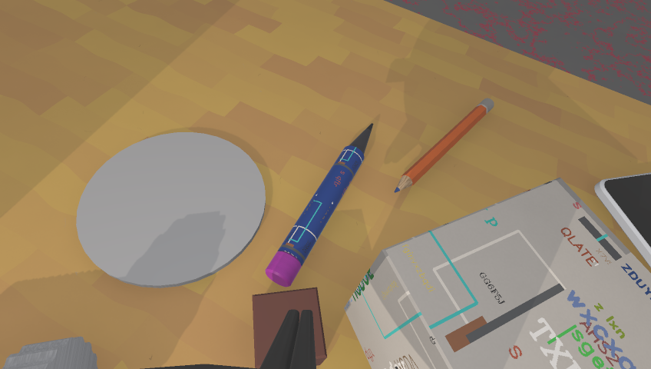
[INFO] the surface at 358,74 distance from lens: 29.1 cm
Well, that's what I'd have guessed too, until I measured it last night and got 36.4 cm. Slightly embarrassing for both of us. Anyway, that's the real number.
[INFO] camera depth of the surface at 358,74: 36.4 cm
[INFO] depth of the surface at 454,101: 35.8 cm
